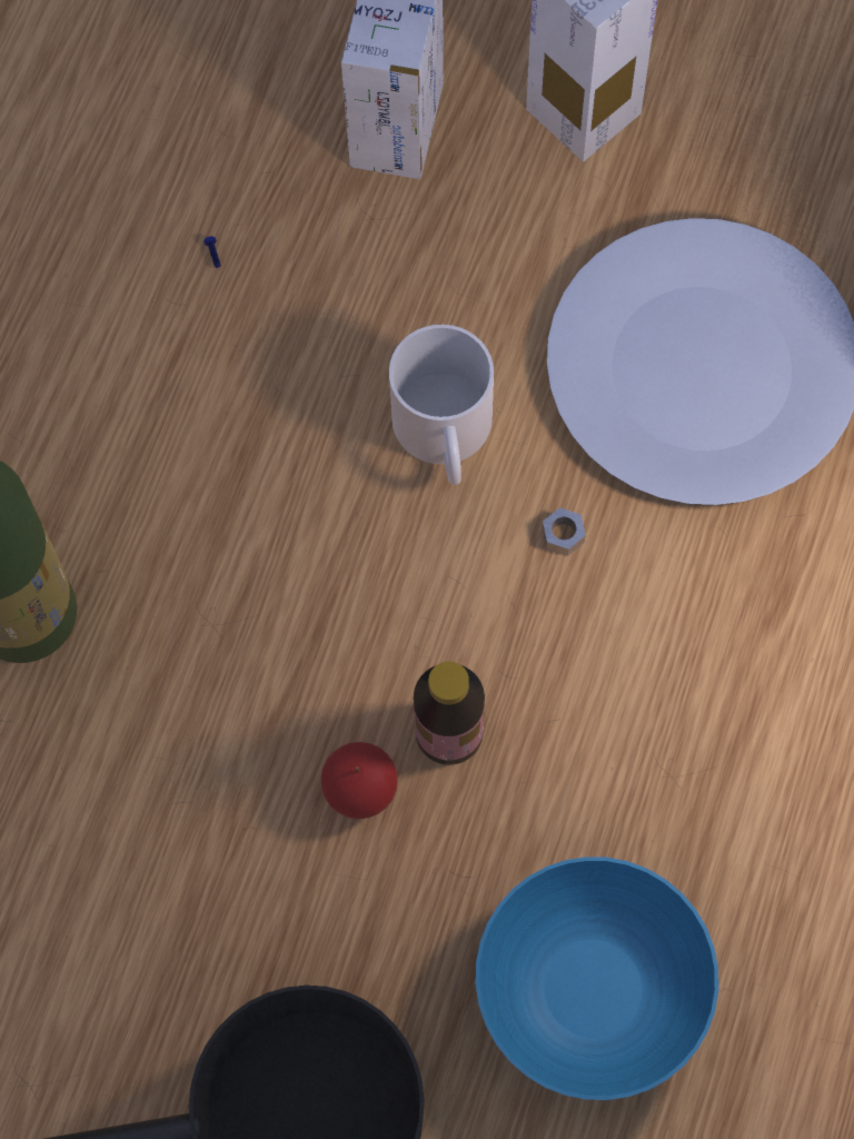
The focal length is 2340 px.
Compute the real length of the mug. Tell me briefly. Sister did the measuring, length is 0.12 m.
0.12 m.
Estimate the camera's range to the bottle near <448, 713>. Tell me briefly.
That's 1.8 m.
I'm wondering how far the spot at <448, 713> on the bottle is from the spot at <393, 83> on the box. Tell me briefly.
It comes to 0.54 m.
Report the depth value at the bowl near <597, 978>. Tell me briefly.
Depth: 1.84 m.
